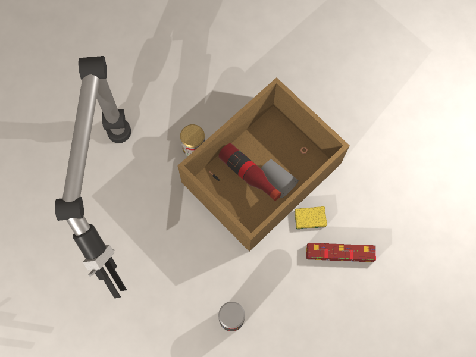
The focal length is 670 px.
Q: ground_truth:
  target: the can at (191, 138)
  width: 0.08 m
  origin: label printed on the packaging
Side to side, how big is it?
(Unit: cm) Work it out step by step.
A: Actual size ~ 8.0 cm (your figure)
No estimate is needed, so the answer is 8.0 cm.
